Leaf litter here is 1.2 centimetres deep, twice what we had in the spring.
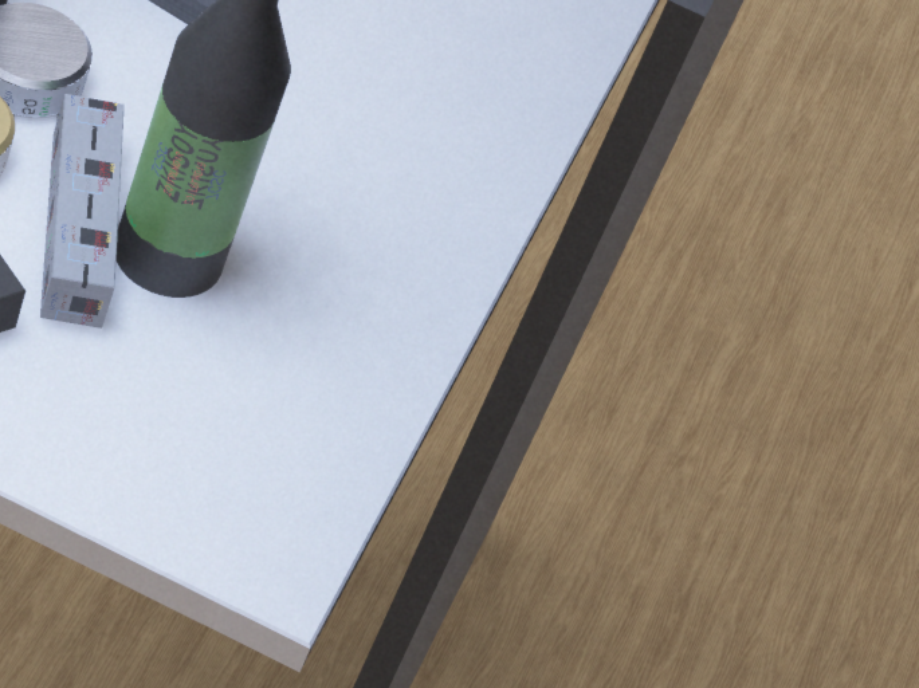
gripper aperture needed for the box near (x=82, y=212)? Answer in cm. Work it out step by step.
Distance ≈ 222.9 cm
Opposite edges: (49, 208), (117, 213)
Apparent size = √((117 - 49)² + (213 - 208)²) = 68 px
Focal length ≈ 3370 px
Physical size = distance × apparent size / focal length = 222.9 × 68 / 3370 = 4.5 cm
